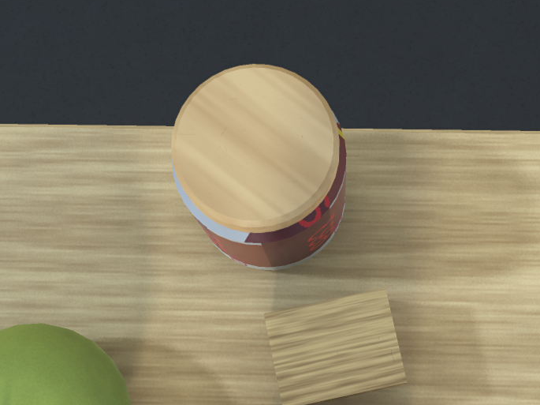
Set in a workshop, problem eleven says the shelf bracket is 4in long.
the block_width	2in
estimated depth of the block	16in
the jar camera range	14in
